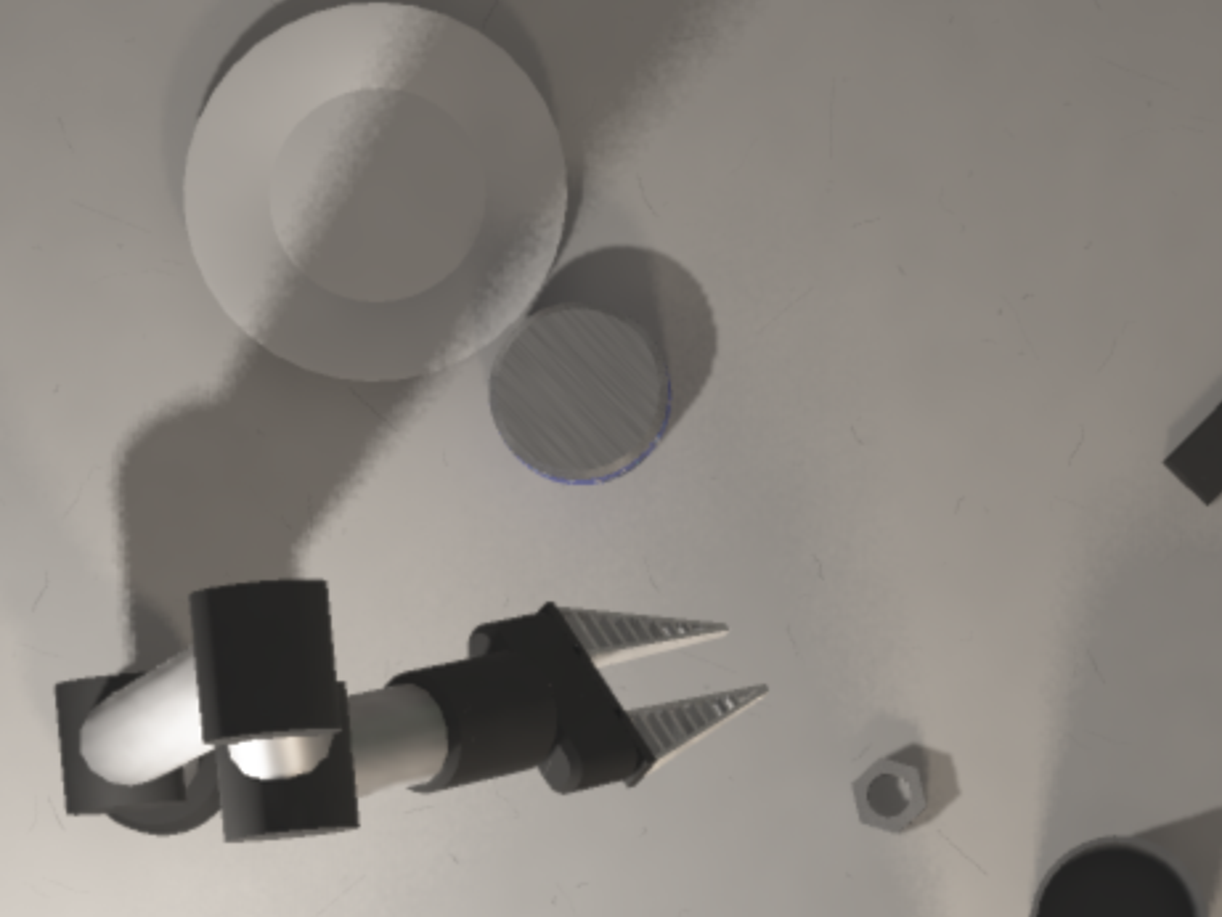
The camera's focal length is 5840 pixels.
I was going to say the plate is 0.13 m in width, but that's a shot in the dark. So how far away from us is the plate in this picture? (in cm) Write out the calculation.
Actual size ≈ 18.0 cm
Edge pixels: (218, 296), (534, 86)
Size in the image = sqrt((534 - 218)^2 + (296 - 86)^2) = 379 px
Distance = focal length * actual size / size in the image = 5840 * 18.0 / 379 = 277.4 cm
